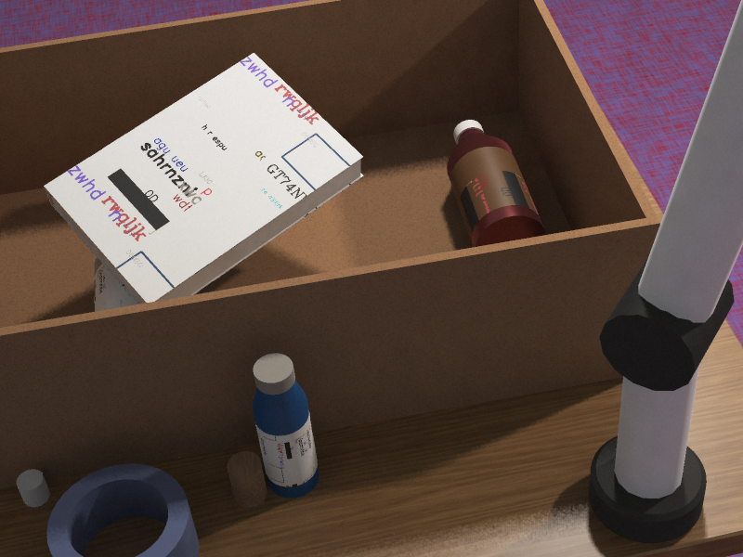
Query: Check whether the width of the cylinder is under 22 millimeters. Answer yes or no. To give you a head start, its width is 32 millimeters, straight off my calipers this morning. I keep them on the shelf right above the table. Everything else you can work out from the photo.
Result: no
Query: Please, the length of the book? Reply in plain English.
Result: 300 millimeters.
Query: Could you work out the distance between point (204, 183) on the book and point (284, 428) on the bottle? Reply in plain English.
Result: I get 344 millimeters.
